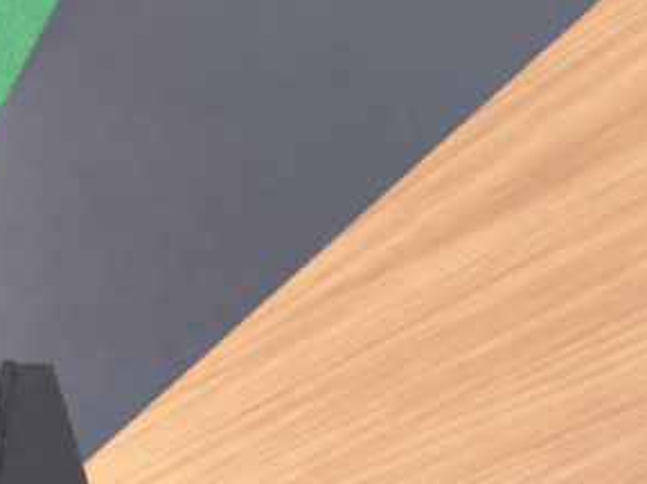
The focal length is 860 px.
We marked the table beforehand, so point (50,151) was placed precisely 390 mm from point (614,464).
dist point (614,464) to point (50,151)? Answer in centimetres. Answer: 39 centimeters
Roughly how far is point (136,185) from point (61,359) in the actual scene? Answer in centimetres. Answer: 10.6 centimeters
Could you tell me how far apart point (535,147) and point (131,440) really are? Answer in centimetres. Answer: 23.7 centimeters
